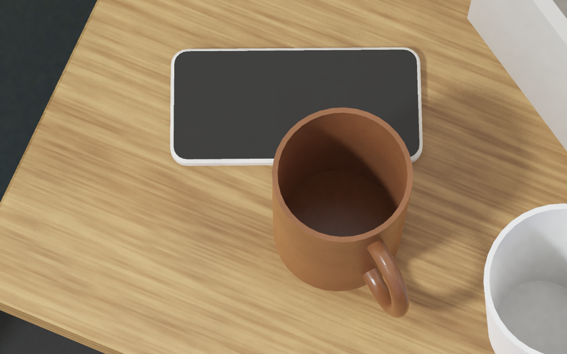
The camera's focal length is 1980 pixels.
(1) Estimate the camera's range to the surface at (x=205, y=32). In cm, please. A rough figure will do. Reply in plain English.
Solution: The range from the camera to the surface at (x=205, y=32) is 122 cm.
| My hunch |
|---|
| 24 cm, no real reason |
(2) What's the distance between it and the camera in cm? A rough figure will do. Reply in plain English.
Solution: The depth of the surface at (x=205, y=32) is 122 cm.
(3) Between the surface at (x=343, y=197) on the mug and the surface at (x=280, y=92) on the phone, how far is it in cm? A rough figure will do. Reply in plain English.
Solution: Taking depth into account, the surface at (x=280, y=92) on the phone and the surface at (x=343, y=197) on the mug are 8 cm apart.
